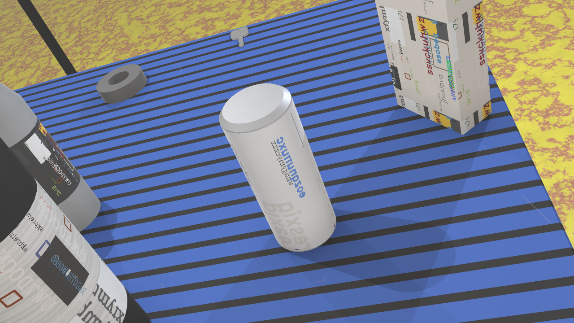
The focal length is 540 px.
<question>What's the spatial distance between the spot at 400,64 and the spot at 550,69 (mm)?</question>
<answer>1380 millimetres.</answer>
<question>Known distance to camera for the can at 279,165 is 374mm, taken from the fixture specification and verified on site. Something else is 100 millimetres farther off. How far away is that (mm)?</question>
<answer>474 millimetres.</answer>
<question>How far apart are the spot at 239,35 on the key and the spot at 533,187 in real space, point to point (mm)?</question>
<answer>484 millimetres.</answer>
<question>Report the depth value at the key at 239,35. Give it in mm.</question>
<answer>772 millimetres.</answer>
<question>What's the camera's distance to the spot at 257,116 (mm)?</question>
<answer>356 millimetres.</answer>
